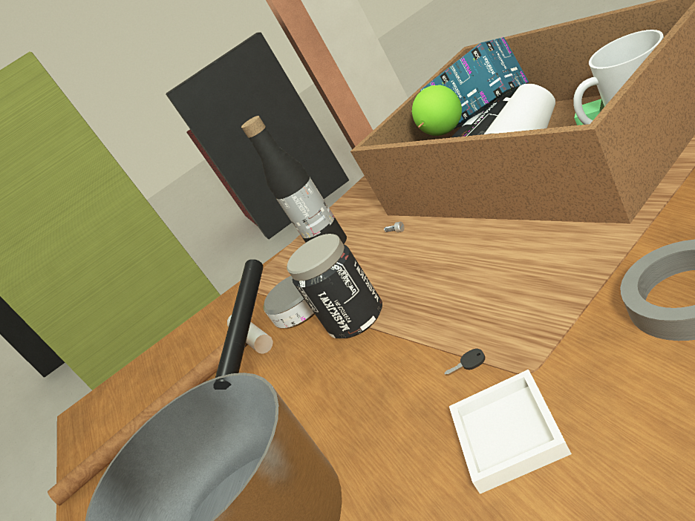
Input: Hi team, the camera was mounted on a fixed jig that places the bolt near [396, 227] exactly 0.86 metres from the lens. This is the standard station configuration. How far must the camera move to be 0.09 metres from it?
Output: 0.77 metres
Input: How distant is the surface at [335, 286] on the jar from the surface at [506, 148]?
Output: ~0.228 metres
